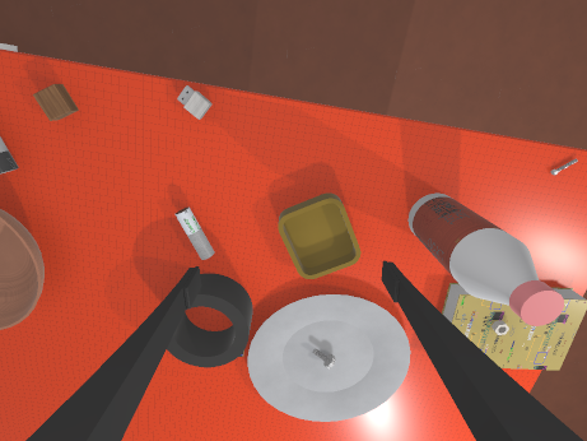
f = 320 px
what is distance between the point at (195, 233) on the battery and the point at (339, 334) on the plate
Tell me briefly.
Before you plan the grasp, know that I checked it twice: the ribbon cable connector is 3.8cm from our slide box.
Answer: Close to 24.3cm.
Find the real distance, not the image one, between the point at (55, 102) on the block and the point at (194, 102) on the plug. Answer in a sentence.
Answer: It comes to 14.1cm.
